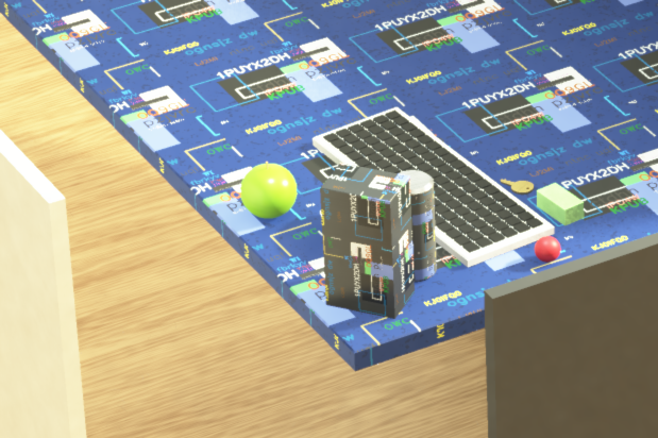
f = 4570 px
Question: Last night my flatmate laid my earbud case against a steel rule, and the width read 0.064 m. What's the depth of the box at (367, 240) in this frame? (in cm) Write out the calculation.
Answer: Physical size ~ 10.7 cm
Opposite edges: (323, 242), (411, 239)
Size in pixels = sqrt((411 - 323)**2 + (242 - 239)**2) = 88 px
Distance from the camera = focal length * physical size / size in pixels = 4570 * 10.7 / 88 = 555.7 cm
